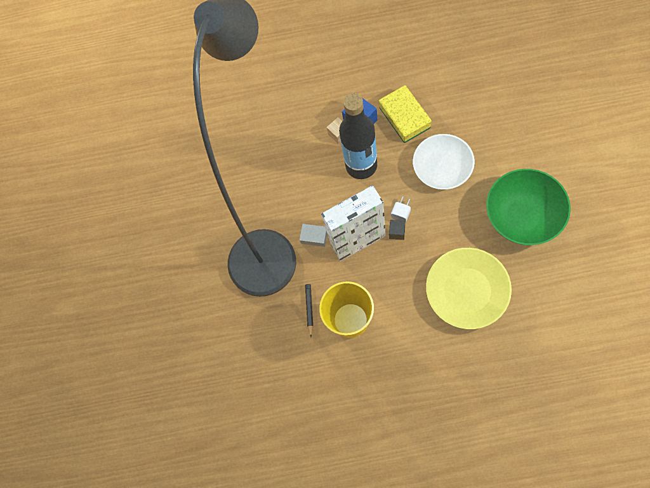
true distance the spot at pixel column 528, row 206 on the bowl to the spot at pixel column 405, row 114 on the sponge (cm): 28.1
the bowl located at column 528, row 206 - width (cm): 14
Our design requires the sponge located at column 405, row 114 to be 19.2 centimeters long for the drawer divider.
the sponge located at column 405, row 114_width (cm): 6.6
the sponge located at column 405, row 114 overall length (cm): 9.7
